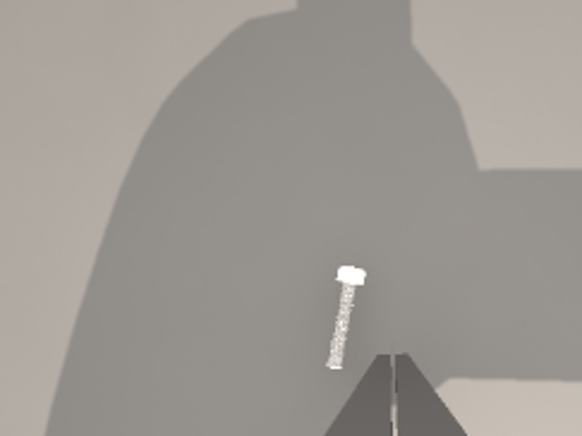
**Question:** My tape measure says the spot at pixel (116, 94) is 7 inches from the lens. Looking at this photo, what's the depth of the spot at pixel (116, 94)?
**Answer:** 7 inches, as you mentioned.

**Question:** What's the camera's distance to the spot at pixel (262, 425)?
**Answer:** The camera is 5 inches from the spot at pixel (262, 425).

